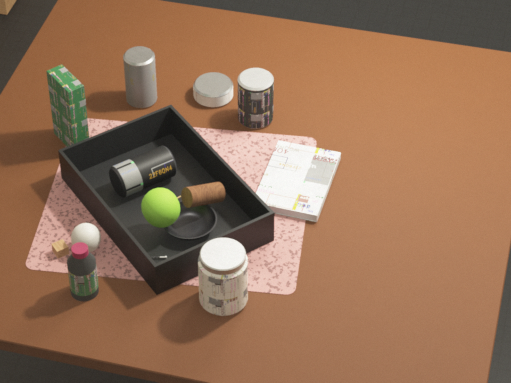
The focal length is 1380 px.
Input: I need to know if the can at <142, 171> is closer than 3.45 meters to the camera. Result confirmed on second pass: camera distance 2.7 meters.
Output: Yes.
